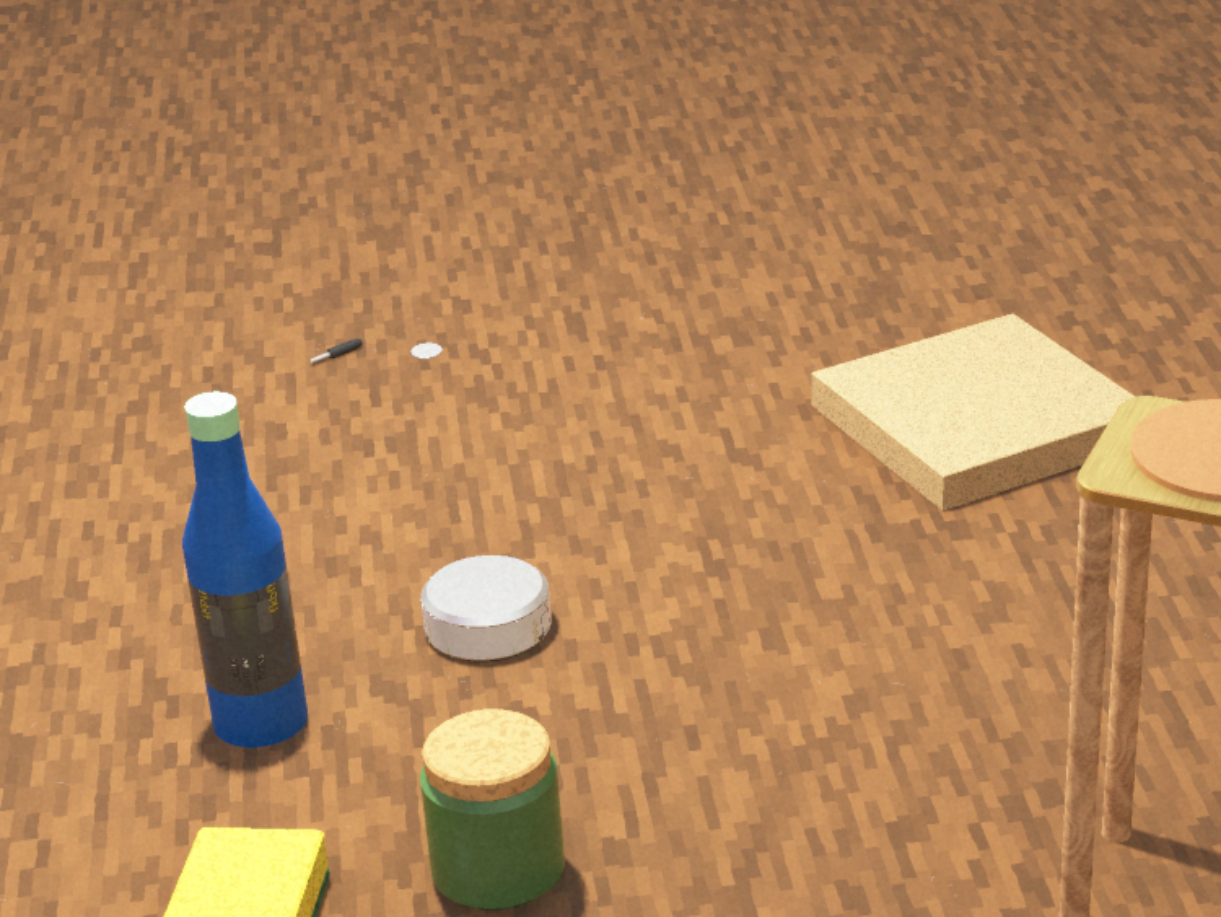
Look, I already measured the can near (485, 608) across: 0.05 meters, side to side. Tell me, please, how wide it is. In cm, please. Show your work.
Actual size = 5.0 cm (from the question)
There's nothing to calculate: the width is 5.0 cm.
